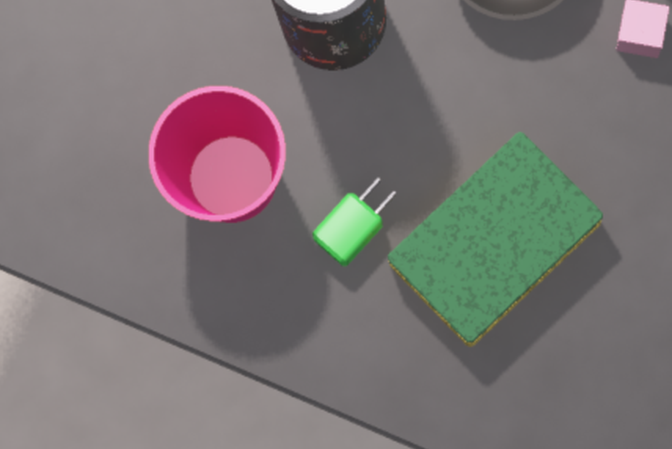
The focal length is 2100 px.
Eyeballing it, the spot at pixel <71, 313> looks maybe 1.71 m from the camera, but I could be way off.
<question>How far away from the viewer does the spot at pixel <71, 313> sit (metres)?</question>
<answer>2.11 m</answer>
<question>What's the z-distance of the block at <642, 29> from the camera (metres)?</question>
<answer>1.28 m</answer>
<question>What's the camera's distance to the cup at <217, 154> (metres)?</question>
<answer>1.31 m</answer>
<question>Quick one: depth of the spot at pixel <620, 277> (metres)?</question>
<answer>1.28 m</answer>
